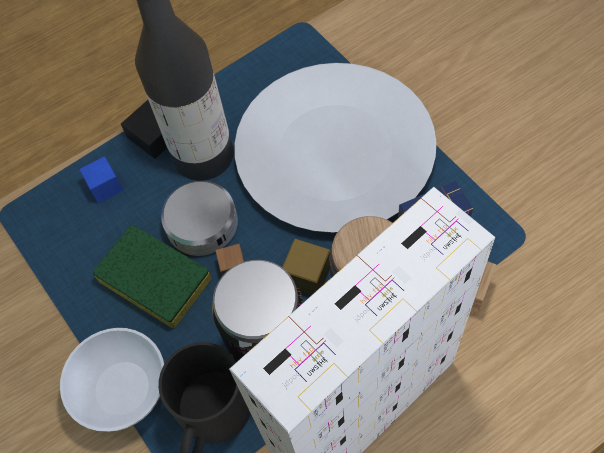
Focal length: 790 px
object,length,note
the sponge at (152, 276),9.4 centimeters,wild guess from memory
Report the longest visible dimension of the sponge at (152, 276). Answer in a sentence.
Along its longest axis, the sponge at (152, 276) measures 11.5 centimeters.

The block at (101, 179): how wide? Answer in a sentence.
The width across the block at (101, 179) works out to 3.4 centimeters.

